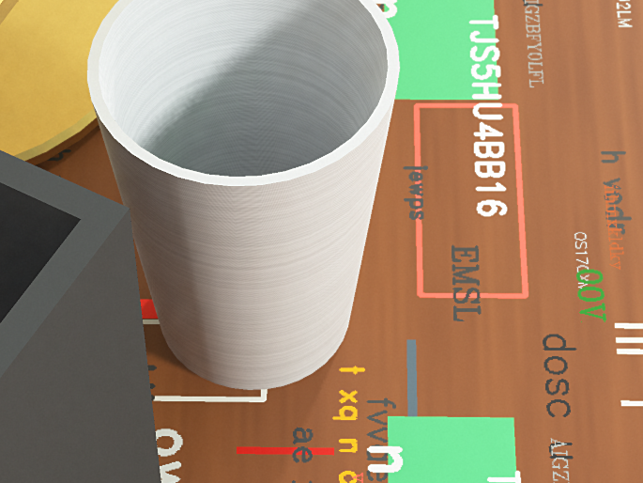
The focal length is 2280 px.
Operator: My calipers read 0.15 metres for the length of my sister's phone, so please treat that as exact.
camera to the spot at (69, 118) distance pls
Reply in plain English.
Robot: Close to 0.715 metres.
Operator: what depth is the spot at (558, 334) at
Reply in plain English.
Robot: Somewhere near 0.674 metres.
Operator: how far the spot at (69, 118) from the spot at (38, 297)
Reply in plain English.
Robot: My estimate is 0.247 metres.
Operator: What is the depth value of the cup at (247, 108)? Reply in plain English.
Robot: About 0.654 metres from the camera.
